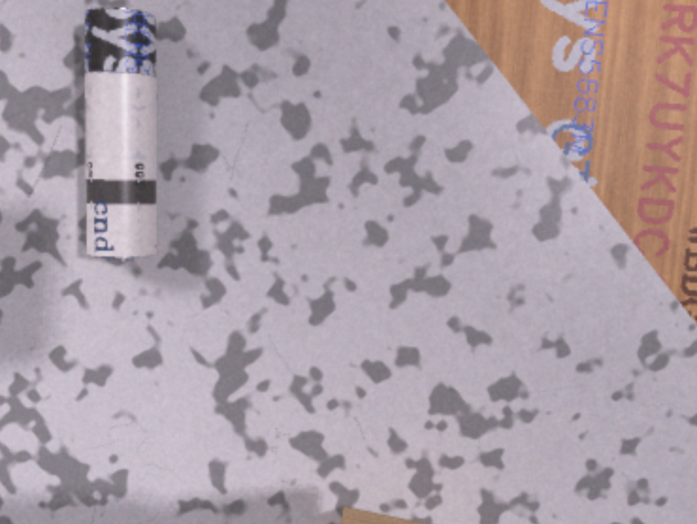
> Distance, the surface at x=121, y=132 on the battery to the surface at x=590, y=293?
10.8 cm
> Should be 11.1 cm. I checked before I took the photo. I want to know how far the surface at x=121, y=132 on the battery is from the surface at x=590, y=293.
11.1 cm
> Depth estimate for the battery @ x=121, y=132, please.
15.1 cm
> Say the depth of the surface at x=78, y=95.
16.4 cm
